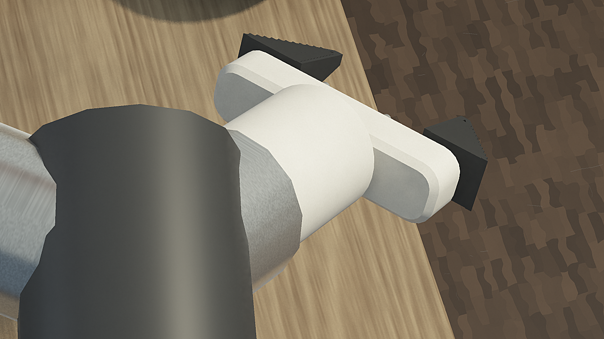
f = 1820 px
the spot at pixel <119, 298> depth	67 cm
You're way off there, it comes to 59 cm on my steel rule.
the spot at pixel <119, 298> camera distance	59 cm
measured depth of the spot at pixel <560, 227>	158 cm
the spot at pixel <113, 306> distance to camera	59 cm
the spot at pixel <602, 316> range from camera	154 cm
